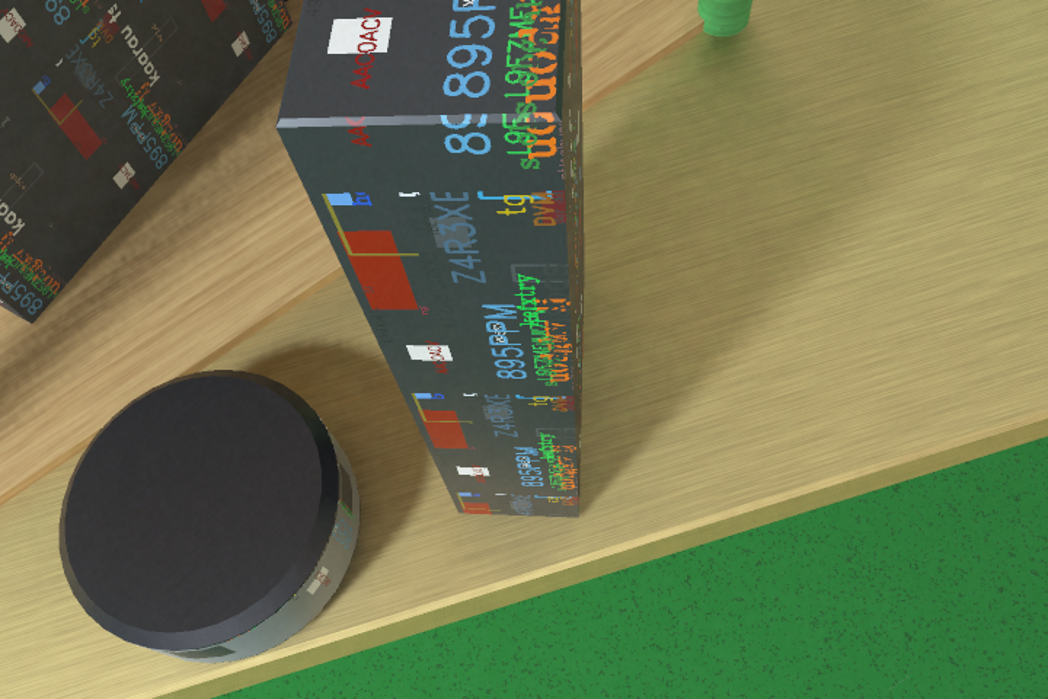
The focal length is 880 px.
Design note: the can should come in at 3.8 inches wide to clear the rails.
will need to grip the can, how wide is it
3.2 inches wide.
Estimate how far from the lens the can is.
Estimated at 10 inches.
